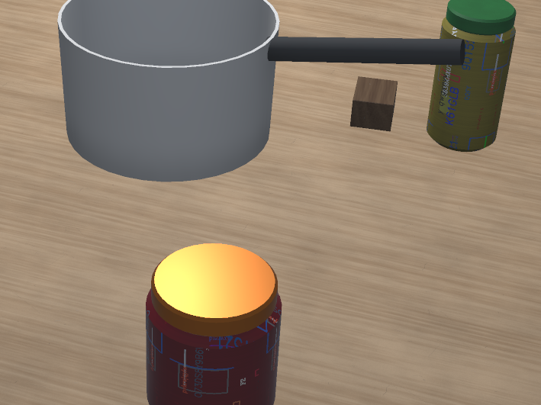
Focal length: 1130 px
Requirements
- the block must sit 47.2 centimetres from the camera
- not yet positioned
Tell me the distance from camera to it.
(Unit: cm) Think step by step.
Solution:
Physical size ≈ 4.0 cm
Edge pixels: (352, 101), (394, 106)
Size in the image = √((394 − 352)² + (106 − 101)²) = 42 px
Depth = focal length × physical size / size in the image = 1130 × 4.0 / 42 = 107.6 cm
